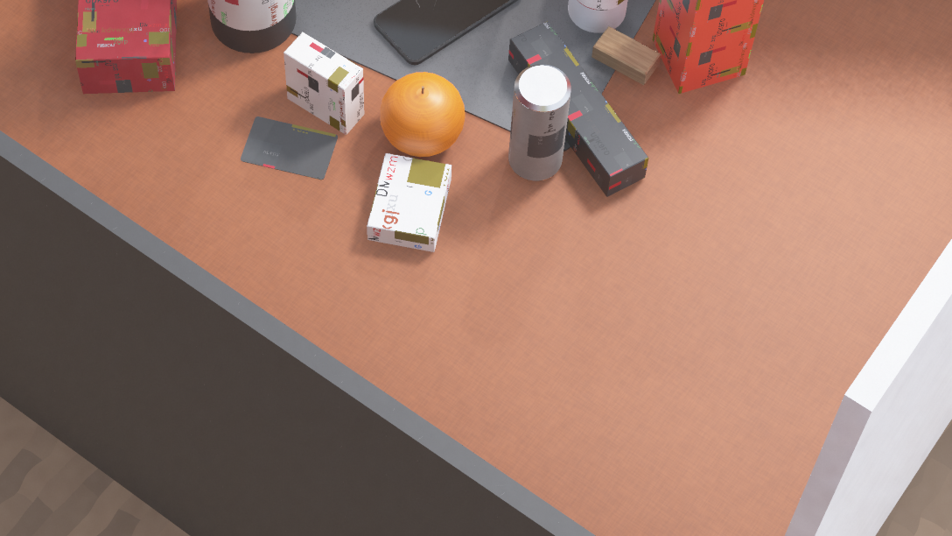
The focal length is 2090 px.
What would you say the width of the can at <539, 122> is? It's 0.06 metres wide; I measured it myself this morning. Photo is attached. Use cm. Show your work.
Real span = 6.0 cm (given)
Answer: 6.0 cm
